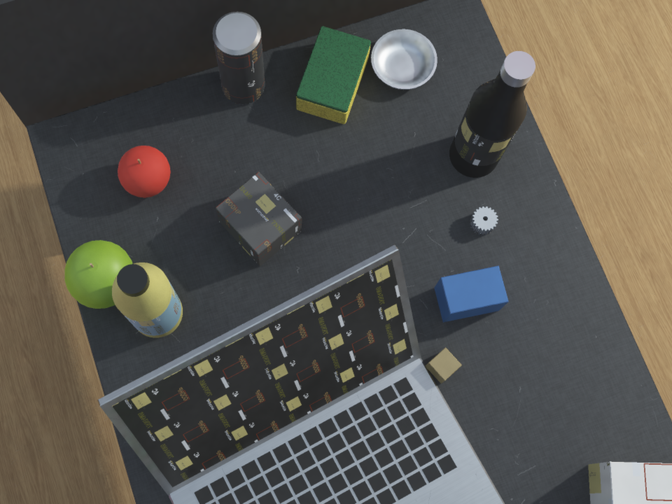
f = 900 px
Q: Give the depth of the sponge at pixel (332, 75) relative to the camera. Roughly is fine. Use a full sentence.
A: The distance between the lens and the sponge at pixel (332, 75) is 107 centimeters.
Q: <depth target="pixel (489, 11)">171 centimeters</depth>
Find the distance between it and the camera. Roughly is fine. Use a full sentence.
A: Along the camera's viewing axis, pixel (489, 11) is 171 centimeters out.
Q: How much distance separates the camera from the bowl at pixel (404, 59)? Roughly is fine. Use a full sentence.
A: The range from the camera to the bowl at pixel (404, 59) is 104 centimeters.
